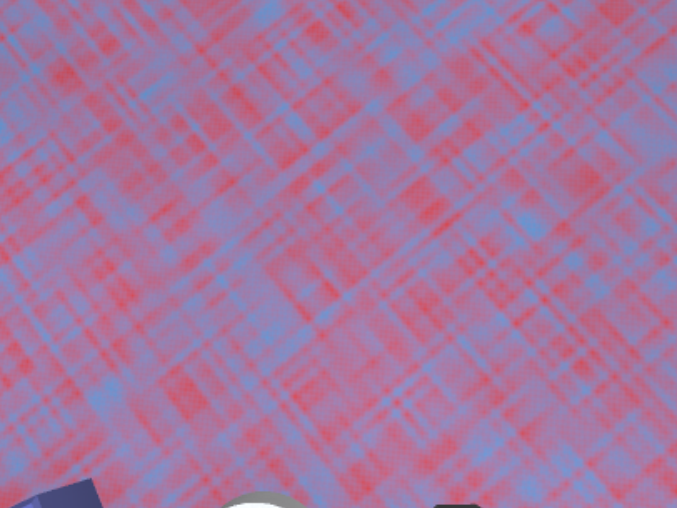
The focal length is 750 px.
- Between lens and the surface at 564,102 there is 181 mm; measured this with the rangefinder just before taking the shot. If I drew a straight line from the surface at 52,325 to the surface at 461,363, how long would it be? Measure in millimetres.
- Around 94 mm.
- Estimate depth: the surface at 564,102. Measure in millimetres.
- 181 mm.
